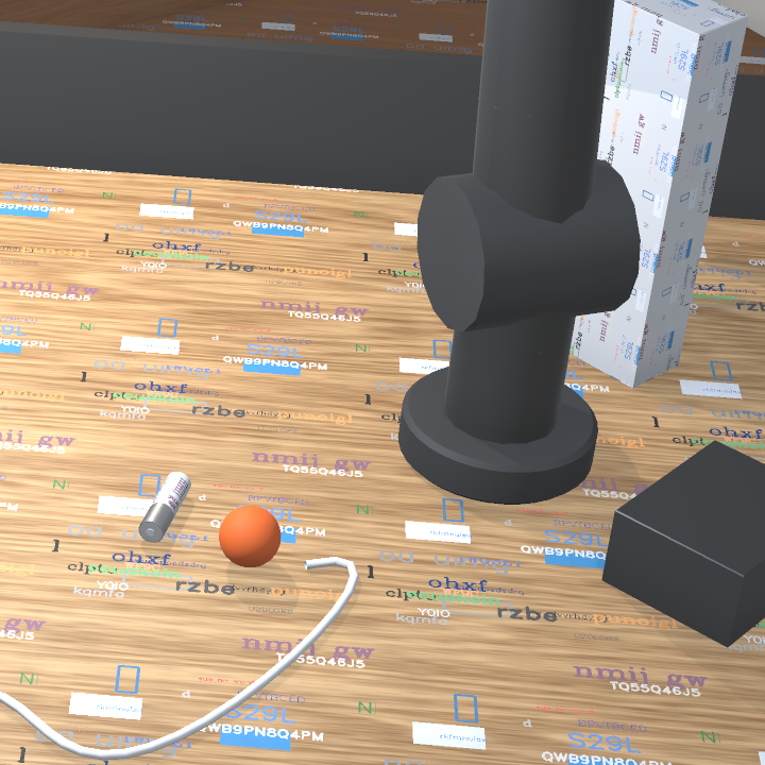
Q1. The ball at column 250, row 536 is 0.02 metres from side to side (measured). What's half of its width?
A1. It works out to 0.01 metres.

